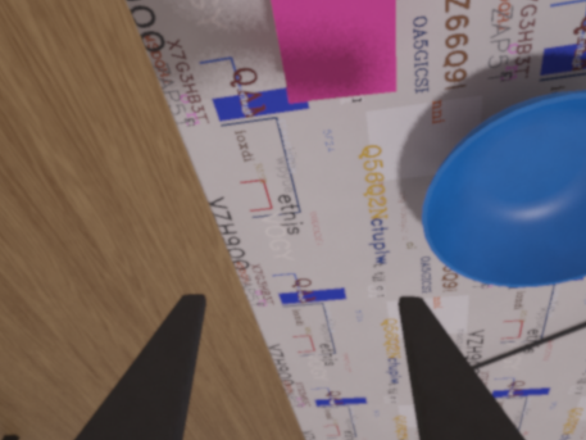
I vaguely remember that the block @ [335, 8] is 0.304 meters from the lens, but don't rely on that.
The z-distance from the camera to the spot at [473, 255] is 0.339 meters.
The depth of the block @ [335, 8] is 0.223 meters.
